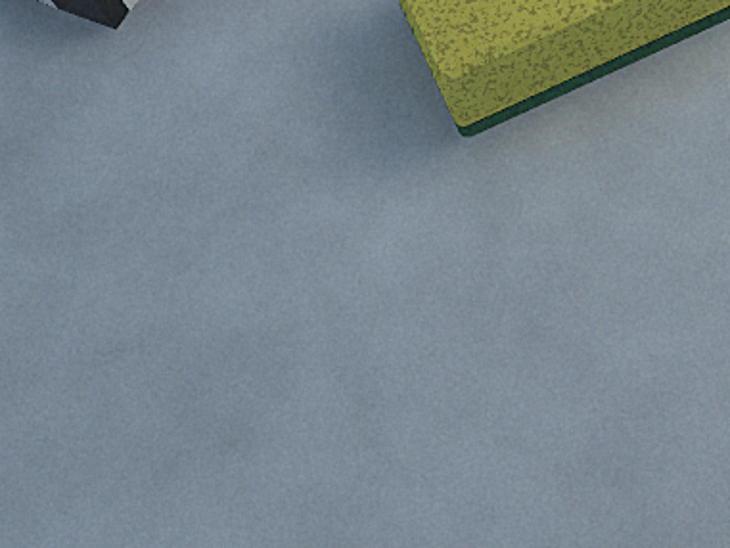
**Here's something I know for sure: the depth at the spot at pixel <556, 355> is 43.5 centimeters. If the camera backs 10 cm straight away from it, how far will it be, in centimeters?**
That would be 53.5 cm.

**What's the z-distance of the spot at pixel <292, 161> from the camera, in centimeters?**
That's 51.6 cm.

